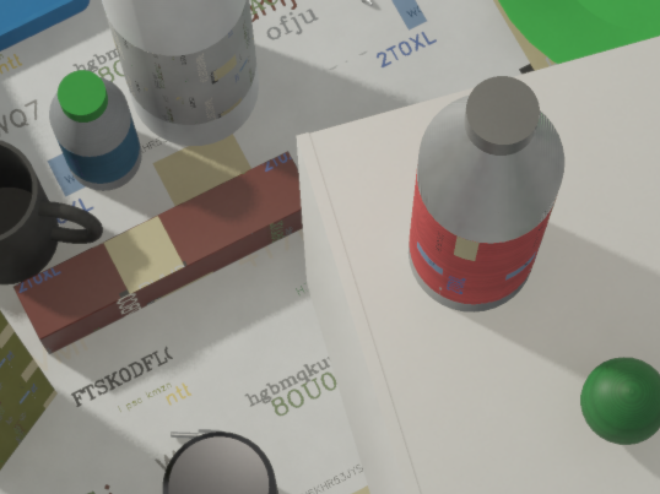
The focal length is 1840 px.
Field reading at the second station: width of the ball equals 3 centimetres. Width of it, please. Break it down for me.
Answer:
Actual span ≈ 3.0 cm, as given
There's nothing to calculate: the width is 3.0 cm.
